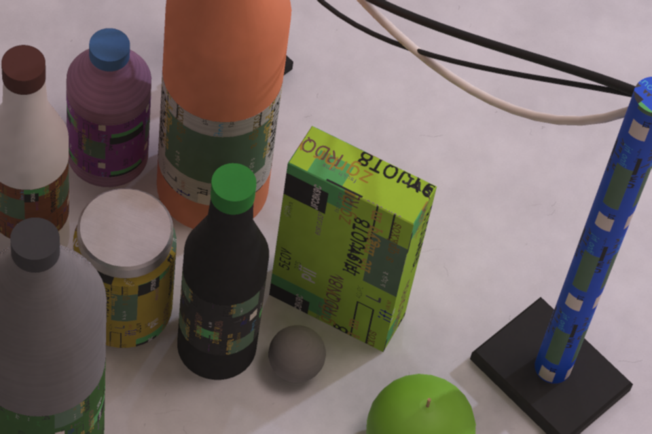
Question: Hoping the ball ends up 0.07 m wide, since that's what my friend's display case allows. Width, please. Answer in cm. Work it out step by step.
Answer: Distance from the camera ≈ 168.2 cm
Edges: (268, 353), (325, 353)
Span in the image = 325 − 268 = 57 px
Focal length ≈ 2280 px
Physical span = distance from the camera × span in the image / focal length = 168.2 × 57 / 2280 = 4.2 cm
